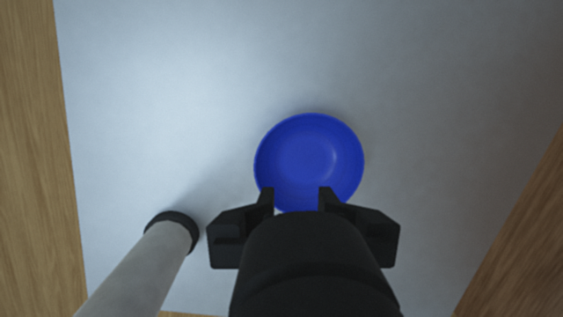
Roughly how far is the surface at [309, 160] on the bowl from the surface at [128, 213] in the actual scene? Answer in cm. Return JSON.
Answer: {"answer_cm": 32.4}
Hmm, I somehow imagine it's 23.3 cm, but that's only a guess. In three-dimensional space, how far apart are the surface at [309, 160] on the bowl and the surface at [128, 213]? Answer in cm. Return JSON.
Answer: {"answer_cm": 32.4}
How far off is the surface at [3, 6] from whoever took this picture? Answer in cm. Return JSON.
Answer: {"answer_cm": 83.7}
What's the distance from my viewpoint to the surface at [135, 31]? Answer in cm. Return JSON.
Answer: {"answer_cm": 29.4}
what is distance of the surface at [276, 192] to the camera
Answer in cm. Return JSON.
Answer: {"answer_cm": 34.9}
